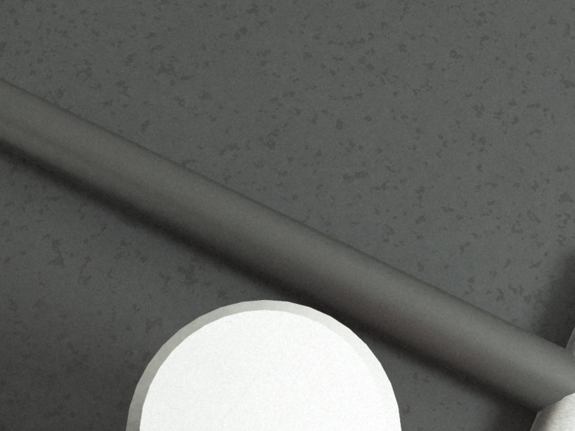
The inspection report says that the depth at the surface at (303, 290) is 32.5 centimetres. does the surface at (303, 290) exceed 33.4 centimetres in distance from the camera No
